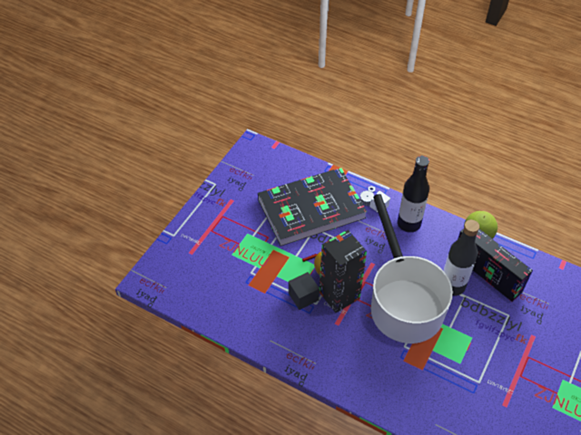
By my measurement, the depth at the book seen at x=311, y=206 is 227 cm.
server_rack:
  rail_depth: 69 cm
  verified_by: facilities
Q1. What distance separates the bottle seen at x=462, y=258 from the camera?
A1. 198 cm

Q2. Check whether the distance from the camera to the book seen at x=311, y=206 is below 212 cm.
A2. no

